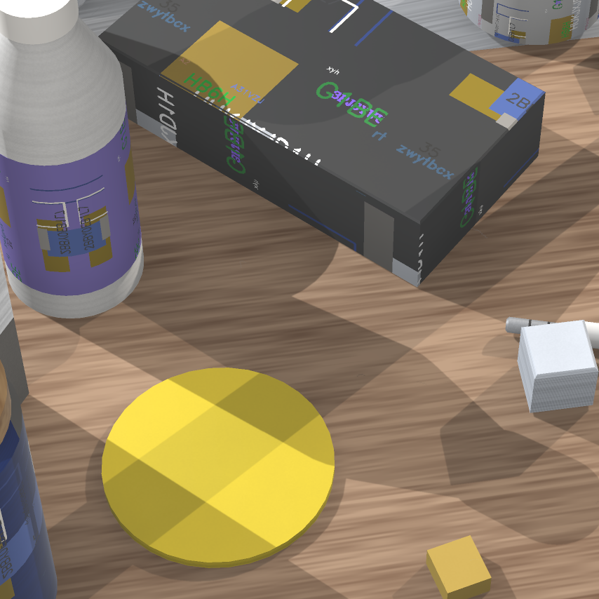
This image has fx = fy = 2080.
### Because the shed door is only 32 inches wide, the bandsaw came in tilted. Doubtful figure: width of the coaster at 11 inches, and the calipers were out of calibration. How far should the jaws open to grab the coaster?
3.5 inches

